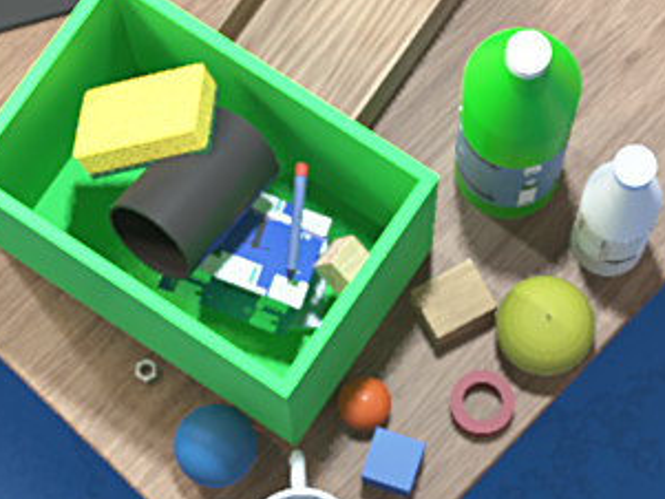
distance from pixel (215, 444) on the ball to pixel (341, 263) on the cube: 17 cm.
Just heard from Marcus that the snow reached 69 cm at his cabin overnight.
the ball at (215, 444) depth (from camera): 202 cm.
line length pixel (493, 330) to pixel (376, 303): 13 cm.
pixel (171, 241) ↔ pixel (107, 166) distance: 8 cm.
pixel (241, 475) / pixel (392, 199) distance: 25 cm.
